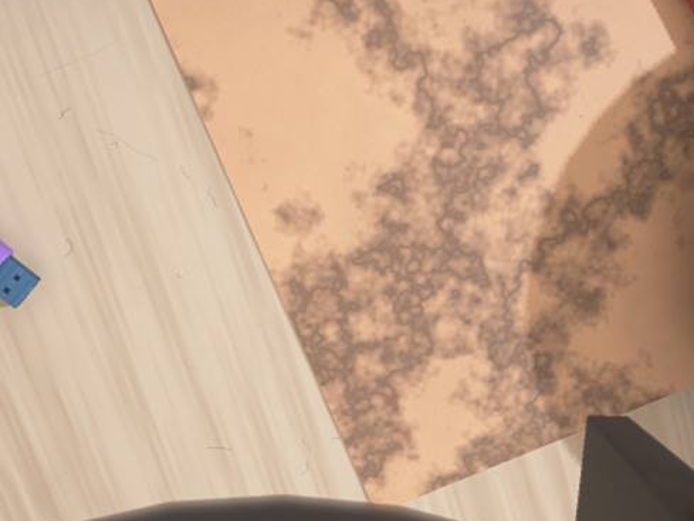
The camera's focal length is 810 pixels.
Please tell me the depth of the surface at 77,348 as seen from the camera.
roughly 26 cm

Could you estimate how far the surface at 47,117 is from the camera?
roughly 25 cm

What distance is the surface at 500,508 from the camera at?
roughly 29 cm

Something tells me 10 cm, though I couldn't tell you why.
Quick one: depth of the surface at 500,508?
roughly 29 cm

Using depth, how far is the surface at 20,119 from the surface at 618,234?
roughly 20 cm

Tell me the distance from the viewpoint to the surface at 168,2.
roughly 25 cm

